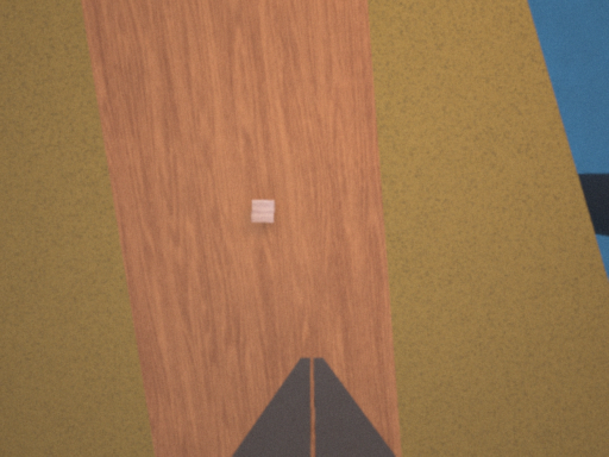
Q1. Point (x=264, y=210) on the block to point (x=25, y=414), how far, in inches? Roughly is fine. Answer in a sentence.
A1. The 3D distance between point (x=264, y=210) on the block and point (x=25, y=414) comes to 13 inches.

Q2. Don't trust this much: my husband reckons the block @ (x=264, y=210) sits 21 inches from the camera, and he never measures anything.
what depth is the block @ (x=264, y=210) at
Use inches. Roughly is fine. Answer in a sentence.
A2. The camera depth at the block @ (x=264, y=210) is 14 inches.

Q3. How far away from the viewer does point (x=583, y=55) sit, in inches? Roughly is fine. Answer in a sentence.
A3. The distance from the camera to point (x=583, y=55) is 36 inches.

